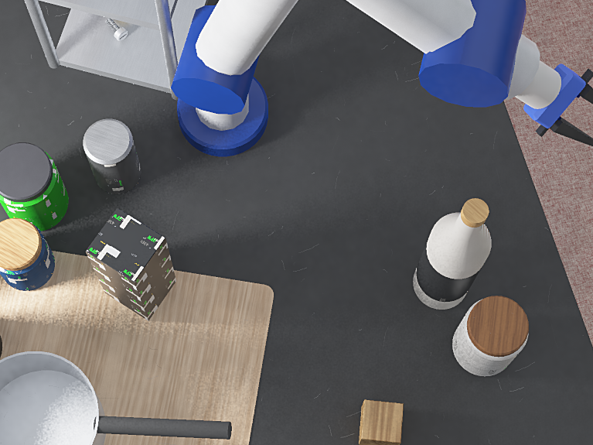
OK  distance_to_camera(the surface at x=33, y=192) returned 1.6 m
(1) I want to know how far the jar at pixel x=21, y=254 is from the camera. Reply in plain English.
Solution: Measured from the camera, the jar at pixel x=21, y=254 is 1.6 m away.
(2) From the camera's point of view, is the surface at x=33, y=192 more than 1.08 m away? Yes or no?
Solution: yes
